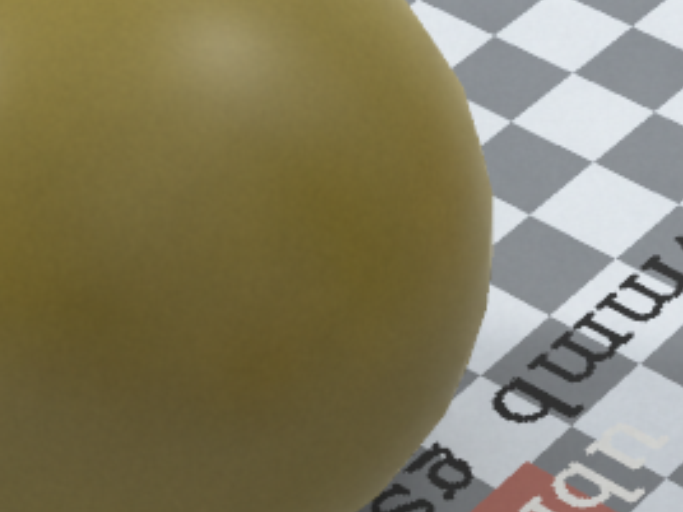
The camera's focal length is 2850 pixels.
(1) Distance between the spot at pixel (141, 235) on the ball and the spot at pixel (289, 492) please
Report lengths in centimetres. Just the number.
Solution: 3.2
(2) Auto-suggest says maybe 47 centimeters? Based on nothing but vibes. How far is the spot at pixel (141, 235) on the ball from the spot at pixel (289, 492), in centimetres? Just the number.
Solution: 3.2
